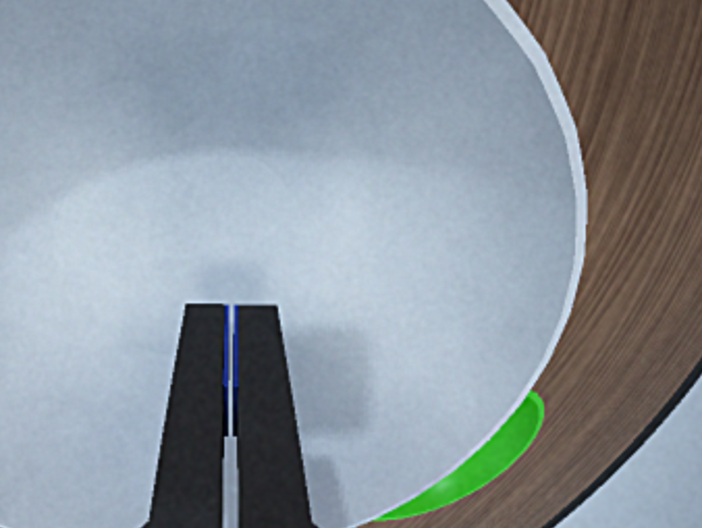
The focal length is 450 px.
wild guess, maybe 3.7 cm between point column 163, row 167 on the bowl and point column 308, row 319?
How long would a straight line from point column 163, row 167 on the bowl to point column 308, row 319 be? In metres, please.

Approx. 0.068 meters

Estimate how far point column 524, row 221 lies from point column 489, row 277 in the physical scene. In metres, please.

Approx. 0.022 meters

